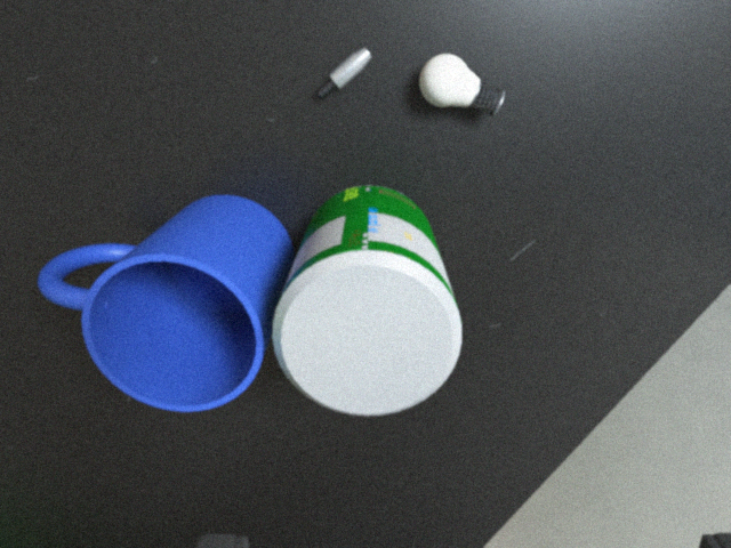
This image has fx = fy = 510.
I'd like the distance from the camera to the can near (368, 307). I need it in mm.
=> 190 millimetres
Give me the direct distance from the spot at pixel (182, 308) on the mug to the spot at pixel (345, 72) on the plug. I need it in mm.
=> 159 millimetres
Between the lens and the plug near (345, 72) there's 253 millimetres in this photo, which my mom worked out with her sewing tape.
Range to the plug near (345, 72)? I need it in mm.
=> 253 millimetres
